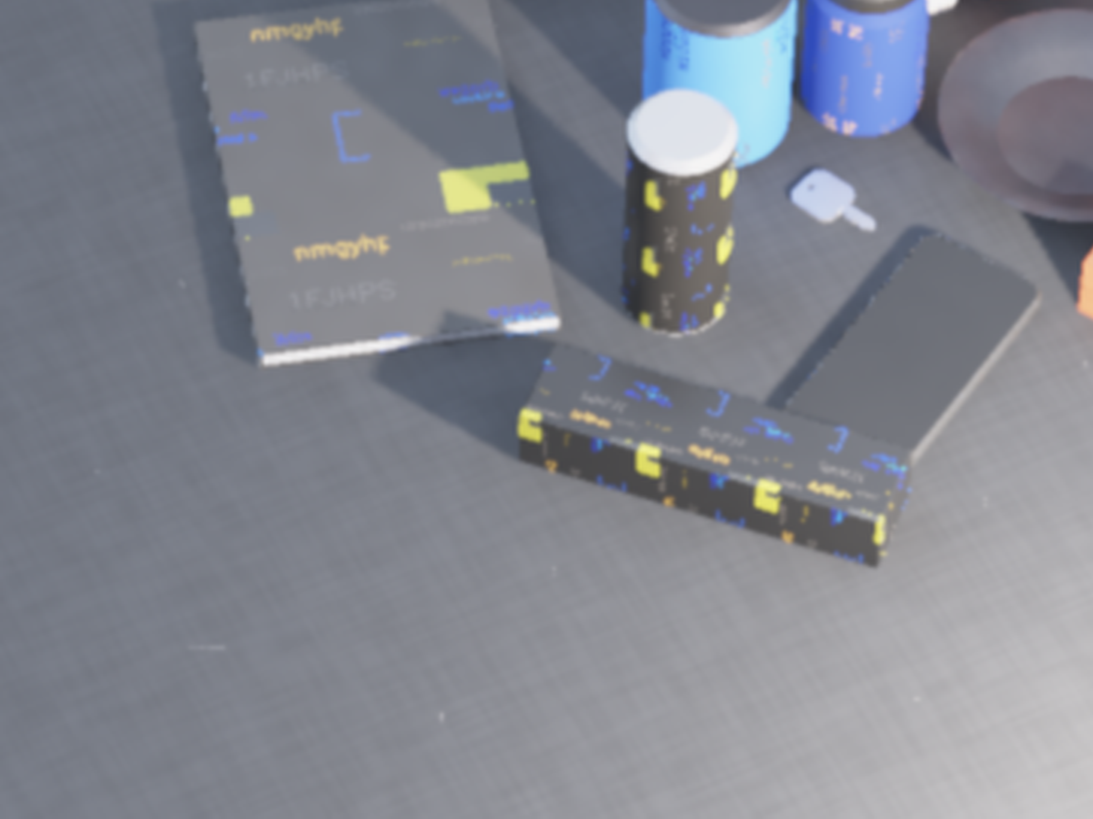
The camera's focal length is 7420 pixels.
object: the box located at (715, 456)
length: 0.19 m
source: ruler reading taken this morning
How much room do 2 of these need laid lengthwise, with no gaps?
0.38 m.
